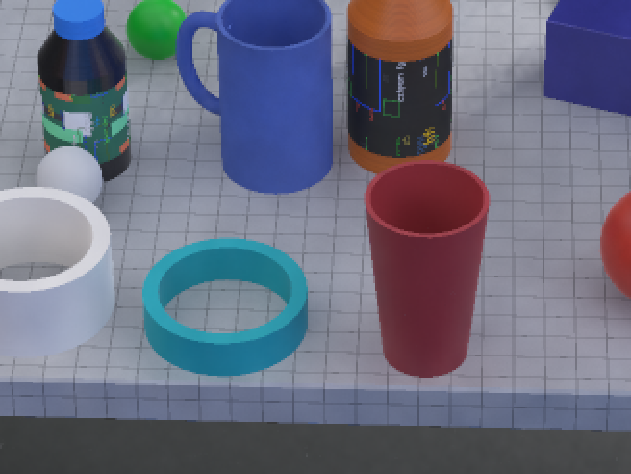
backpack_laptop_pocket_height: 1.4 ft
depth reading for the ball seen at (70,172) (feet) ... 6.2
